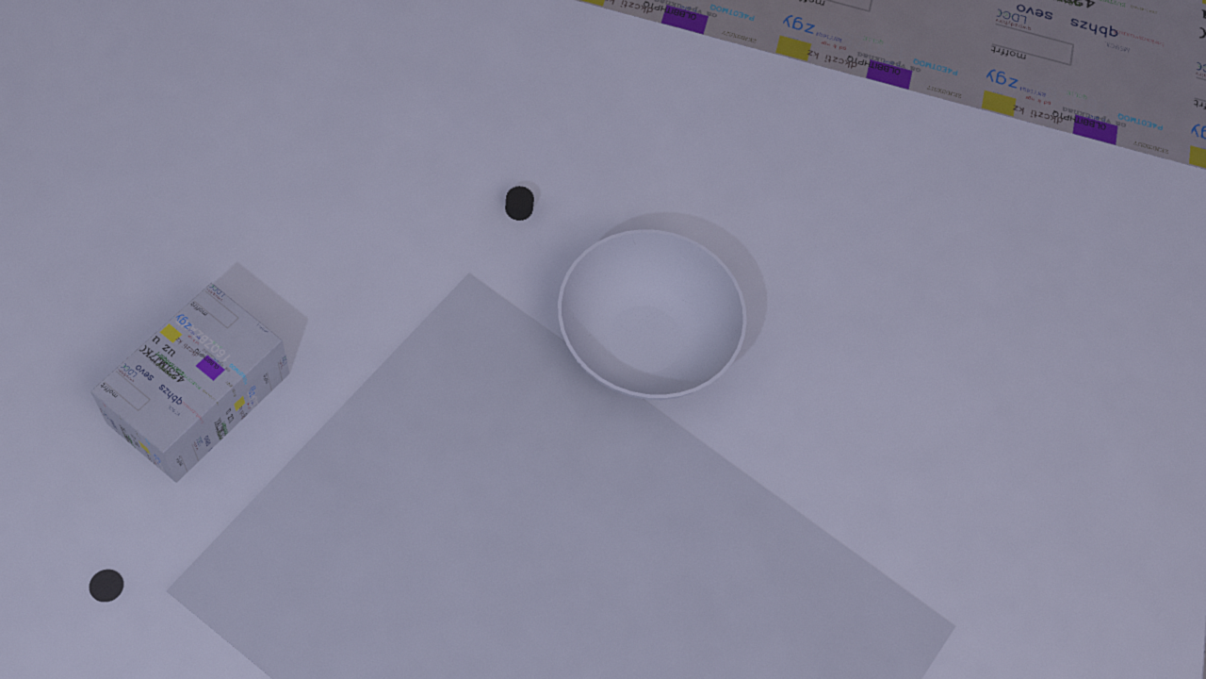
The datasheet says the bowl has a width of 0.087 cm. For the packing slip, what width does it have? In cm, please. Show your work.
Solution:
0.087 cm can't be right, so I'll go by the picture.
Depth ≈ 121.8 cm
Edge pixels: (558, 314), (745, 314)
Span in the image = 745 - 558 = 187 px
Focal length ≈ 1470 px
Physical span = depth × span in the image / focal length = 121.8 × 187 / 1470 = 15.5 cm
